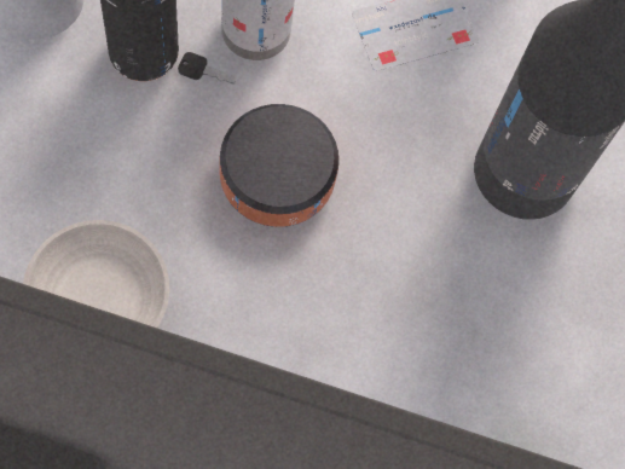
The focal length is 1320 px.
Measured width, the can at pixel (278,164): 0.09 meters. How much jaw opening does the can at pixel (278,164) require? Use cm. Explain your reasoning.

Actual span ~ 9.0 cm (as stated)
Answer: 9.0 cm
